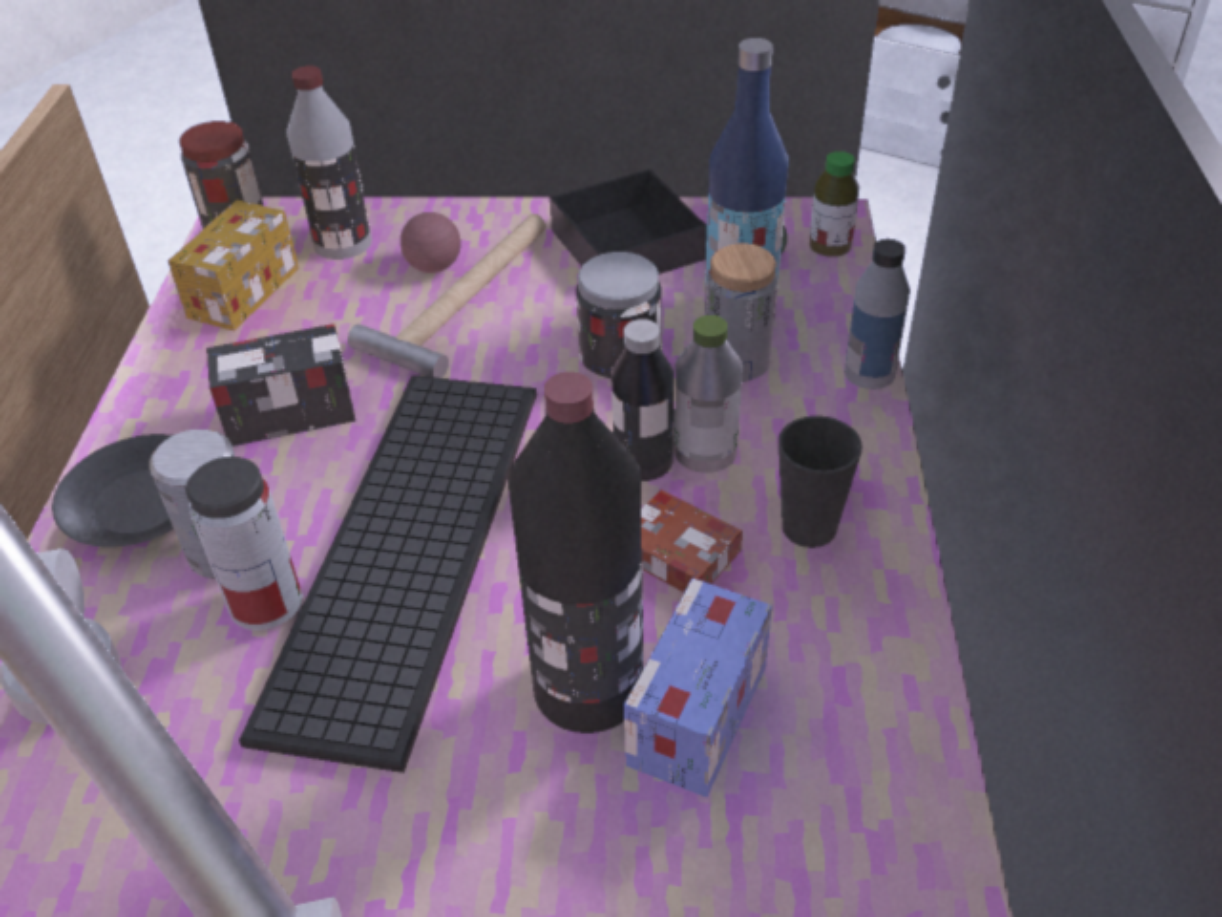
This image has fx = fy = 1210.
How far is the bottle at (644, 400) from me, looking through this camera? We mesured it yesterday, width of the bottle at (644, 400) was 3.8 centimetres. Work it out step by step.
True size: about 3.8 cm (given)
Endpoints: (613, 400), (673, 400)
Size in pixels = 673 - 613 = 60 px
Depth = focal length * true size / size in pixels = 1210 * 3.8 / 60 = 76.6 cm
